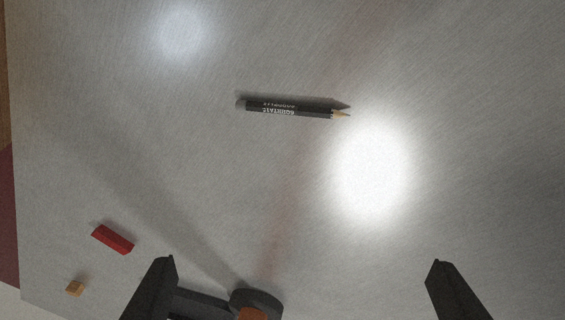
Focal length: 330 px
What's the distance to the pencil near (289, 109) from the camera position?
It's 252 mm away.
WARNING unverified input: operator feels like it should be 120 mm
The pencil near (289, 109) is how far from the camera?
252 mm or so.
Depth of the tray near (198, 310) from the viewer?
It's 634 mm away.
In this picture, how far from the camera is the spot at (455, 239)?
Somewhere near 322 mm.
